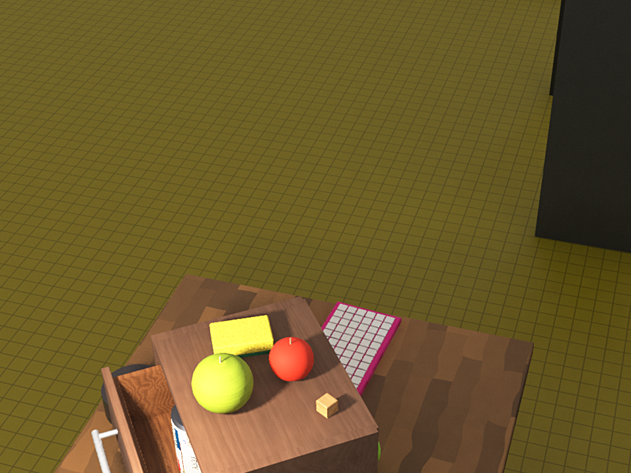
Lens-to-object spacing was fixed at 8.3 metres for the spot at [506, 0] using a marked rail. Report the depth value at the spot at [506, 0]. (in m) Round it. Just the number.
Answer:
8.3
